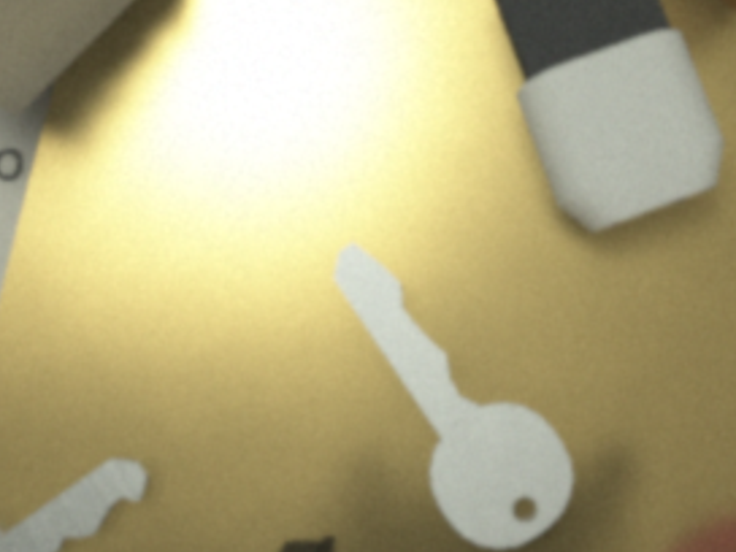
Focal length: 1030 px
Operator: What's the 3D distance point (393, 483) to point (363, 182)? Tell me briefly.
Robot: About 48 millimetres, straight-line.
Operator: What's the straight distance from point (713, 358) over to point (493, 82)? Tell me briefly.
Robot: Roughly 57 millimetres in a straight line.
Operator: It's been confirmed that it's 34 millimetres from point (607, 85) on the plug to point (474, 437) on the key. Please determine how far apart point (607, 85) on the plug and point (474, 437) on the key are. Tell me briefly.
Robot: It comes to 34 millimetres.
